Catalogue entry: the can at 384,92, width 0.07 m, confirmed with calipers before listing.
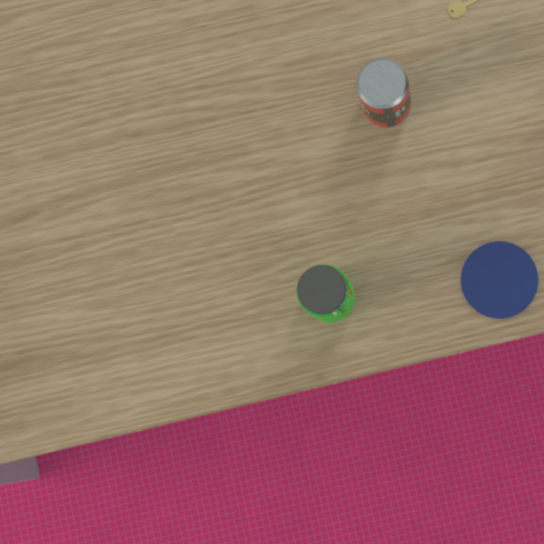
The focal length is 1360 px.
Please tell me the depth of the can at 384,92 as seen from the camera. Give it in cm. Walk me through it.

Real size = 7.0 cm, as given
Opposite edges: (360, 98), (408, 86)
Size in the image = √((408 - 360)² + (98 - 86)²) = 49 px
Distance from the camera = focal length · real size / size in the image = 1360 · 7.0 / 49 = 194.3 cm
